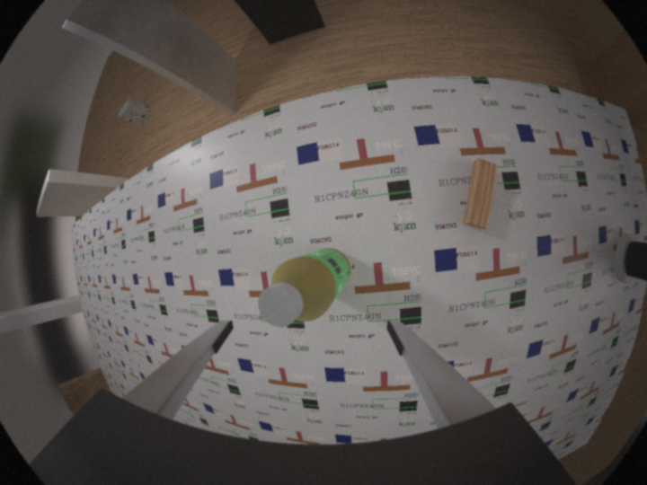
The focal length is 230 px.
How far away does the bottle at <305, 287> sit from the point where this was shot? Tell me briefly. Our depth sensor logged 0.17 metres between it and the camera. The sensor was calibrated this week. 0.17 metres from the camera.
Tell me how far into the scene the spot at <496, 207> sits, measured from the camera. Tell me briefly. The depth is 0.233 metres.
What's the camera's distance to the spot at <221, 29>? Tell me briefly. Depth: 1.227 metres.
